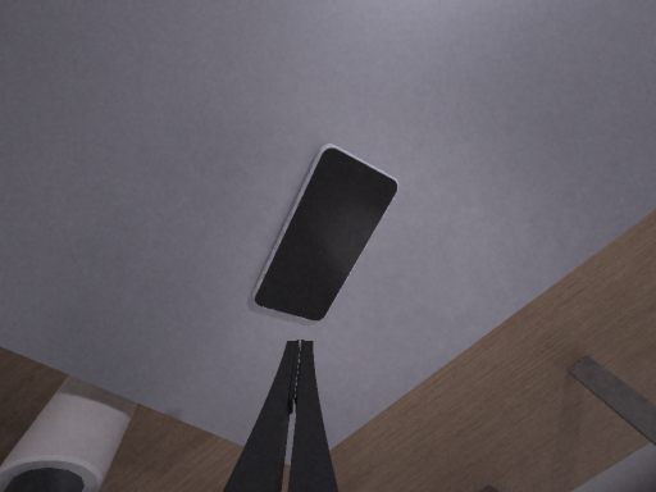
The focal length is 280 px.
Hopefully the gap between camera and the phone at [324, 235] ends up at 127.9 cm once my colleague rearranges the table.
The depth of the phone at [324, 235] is 23.4 cm.
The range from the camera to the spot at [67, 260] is 20.8 cm.
